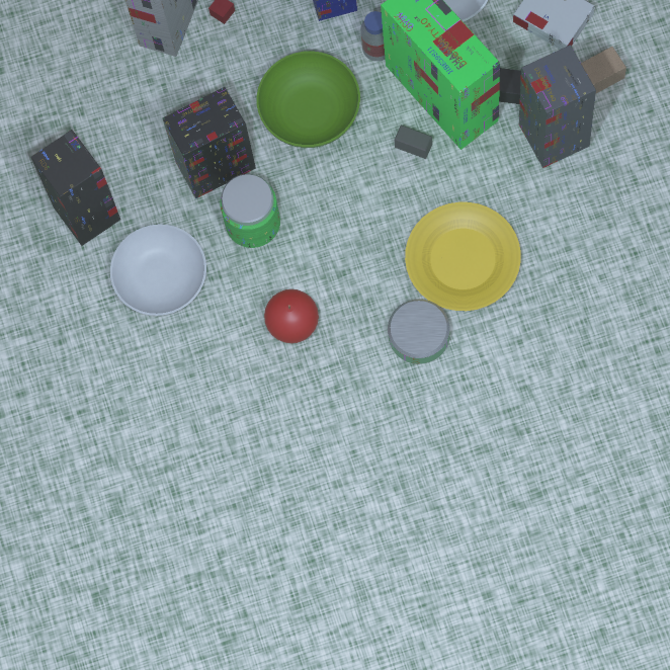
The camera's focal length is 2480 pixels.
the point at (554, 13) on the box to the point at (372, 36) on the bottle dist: 0.26 meters
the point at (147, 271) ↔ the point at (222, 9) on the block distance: 0.4 meters
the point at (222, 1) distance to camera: 3.55 meters
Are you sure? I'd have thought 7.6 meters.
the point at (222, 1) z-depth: 3.55 meters
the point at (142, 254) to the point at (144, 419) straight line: 0.24 meters
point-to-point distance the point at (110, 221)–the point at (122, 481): 0.37 meters
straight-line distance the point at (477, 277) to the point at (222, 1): 0.55 meters
